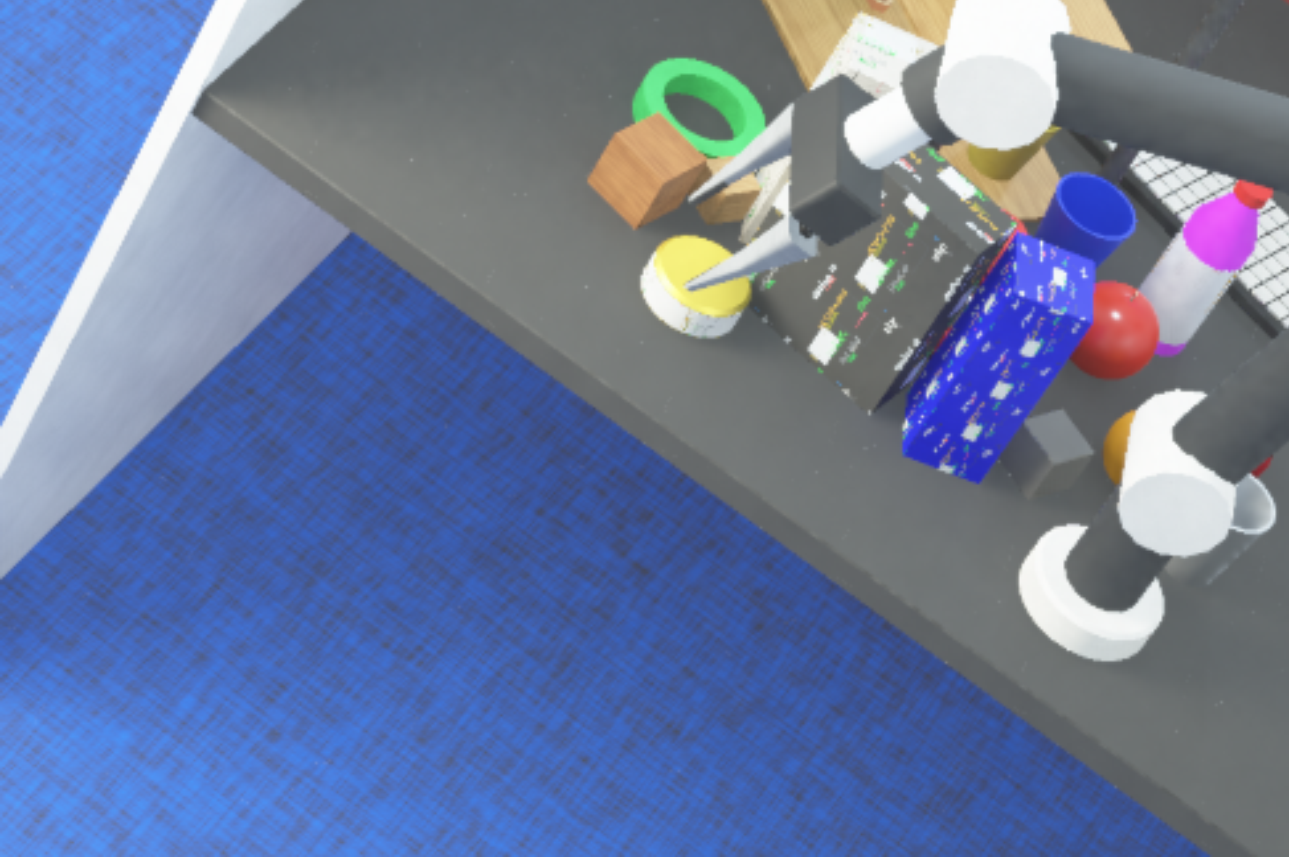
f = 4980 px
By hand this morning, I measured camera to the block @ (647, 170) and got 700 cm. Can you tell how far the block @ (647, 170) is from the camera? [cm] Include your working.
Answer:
Depth ≈ 700.0 cm (your figure)
Answer: 700.0 cm
